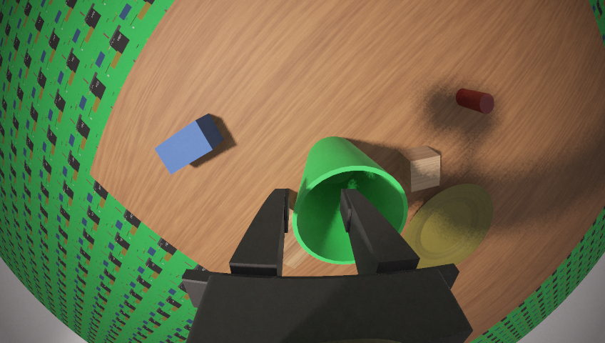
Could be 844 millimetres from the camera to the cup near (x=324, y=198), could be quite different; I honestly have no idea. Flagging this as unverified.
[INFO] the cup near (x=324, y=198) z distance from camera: 237 millimetres.
